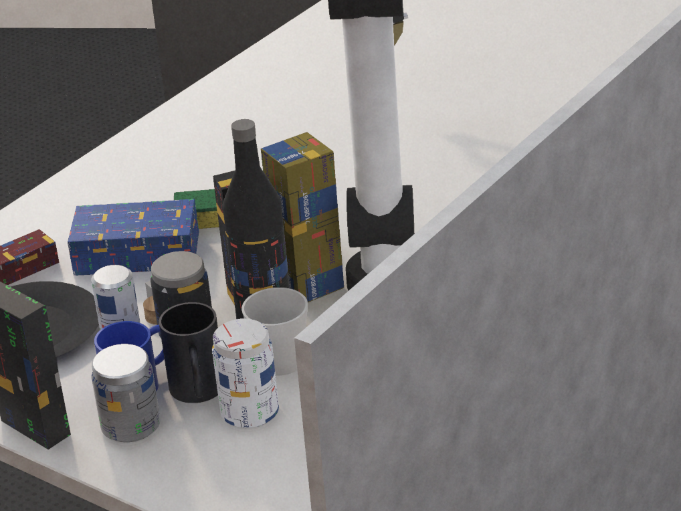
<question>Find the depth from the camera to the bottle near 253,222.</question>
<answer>2.17 metres</answer>
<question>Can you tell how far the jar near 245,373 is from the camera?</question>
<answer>2.05 metres</answer>
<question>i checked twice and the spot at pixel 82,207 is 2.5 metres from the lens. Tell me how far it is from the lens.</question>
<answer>2.5 metres</answer>
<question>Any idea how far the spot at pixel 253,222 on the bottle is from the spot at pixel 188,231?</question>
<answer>0.25 metres</answer>
